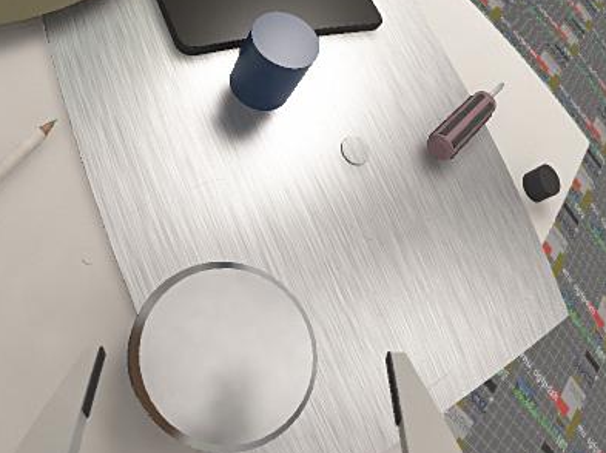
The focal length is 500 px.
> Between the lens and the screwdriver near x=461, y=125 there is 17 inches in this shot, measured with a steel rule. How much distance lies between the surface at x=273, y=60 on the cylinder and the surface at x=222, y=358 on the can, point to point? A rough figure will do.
8 inches
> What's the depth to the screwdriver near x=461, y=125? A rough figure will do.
17 inches
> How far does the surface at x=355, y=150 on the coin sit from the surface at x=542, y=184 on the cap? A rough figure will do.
8 inches
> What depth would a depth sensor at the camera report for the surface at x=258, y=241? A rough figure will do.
14 inches
